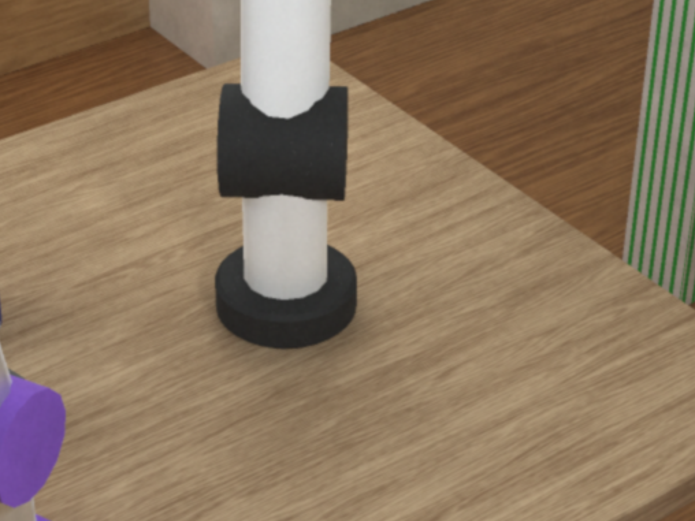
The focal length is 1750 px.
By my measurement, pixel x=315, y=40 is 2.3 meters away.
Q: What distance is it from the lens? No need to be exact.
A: 2.3 meters
